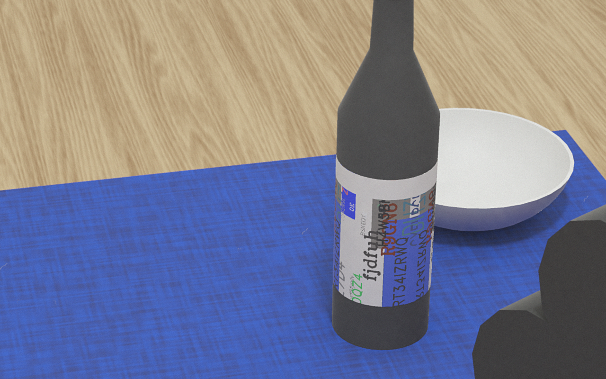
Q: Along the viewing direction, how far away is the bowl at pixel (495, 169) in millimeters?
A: approx. 1690 mm
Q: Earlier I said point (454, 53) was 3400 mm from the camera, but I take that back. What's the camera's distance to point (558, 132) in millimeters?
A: approx. 1775 mm
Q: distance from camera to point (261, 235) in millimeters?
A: approx. 1604 mm
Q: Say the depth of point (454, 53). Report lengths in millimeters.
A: approx. 3510 mm
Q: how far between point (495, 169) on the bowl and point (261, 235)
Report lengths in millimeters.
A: approx. 231 mm
